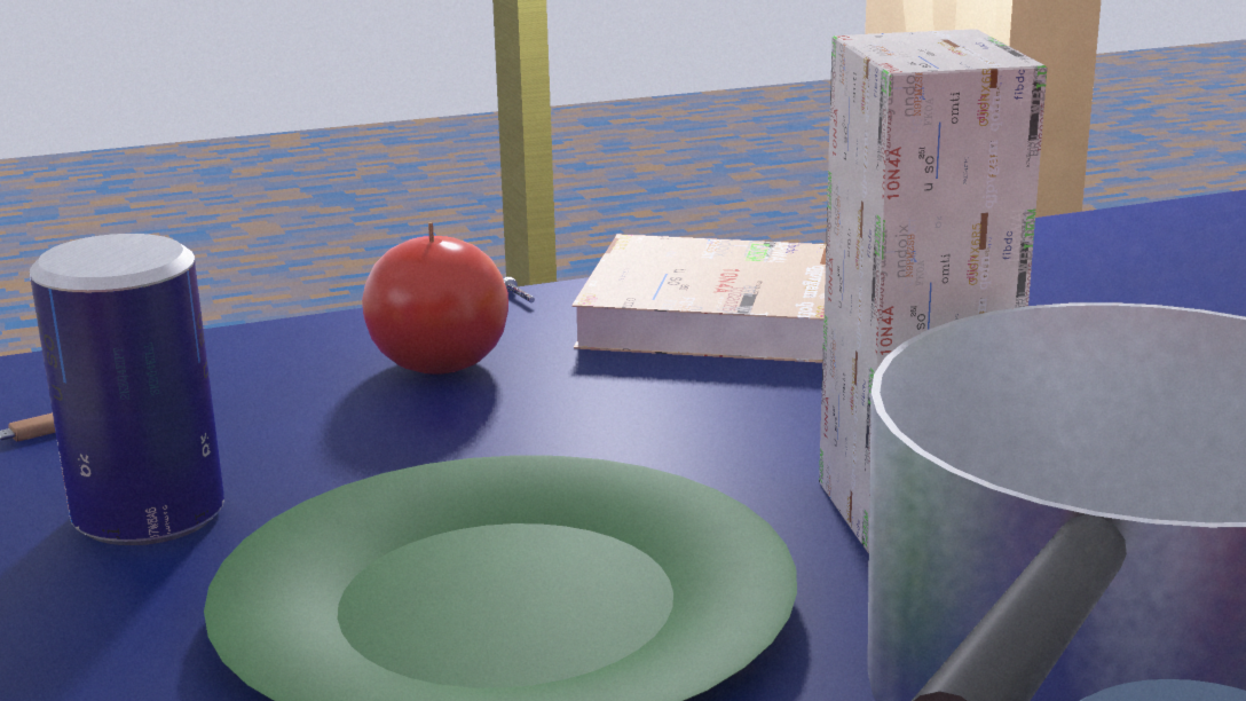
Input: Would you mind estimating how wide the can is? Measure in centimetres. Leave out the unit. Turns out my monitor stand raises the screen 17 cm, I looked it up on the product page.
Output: 6.4
